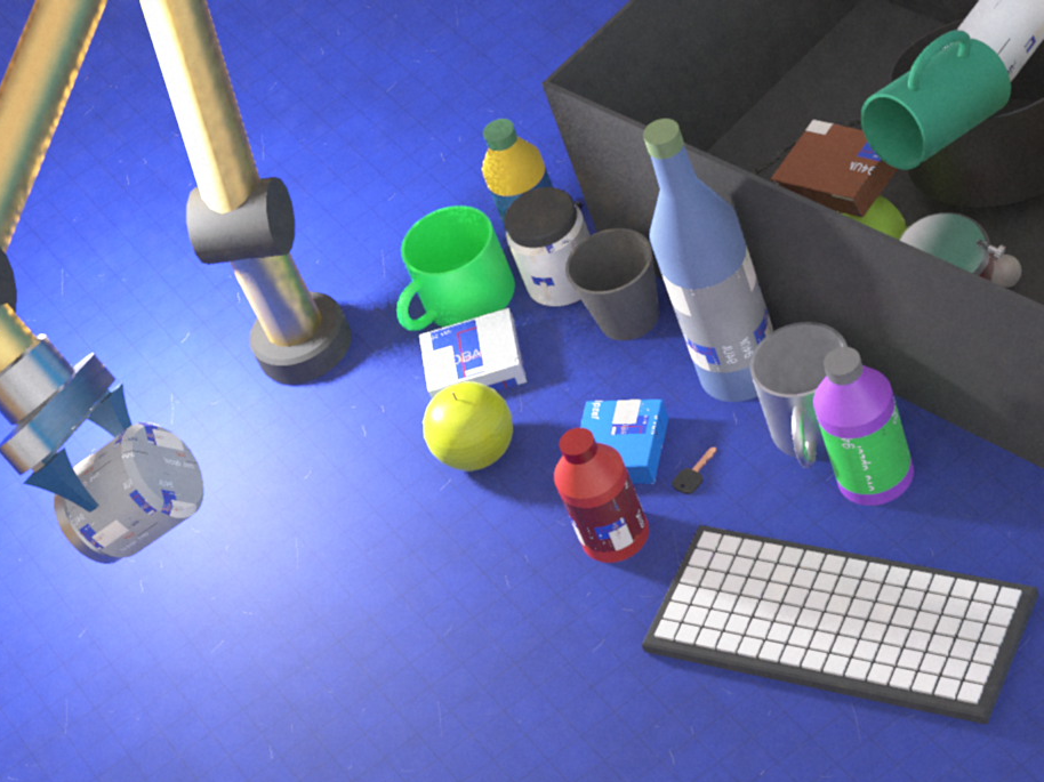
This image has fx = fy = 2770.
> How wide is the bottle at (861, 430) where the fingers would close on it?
0.06 meters
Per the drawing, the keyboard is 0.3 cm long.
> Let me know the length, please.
It looks closer to 0.3 meters, so I'd double-check that 0.3 cm.
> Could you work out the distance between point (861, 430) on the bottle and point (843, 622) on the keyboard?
0.16 meters
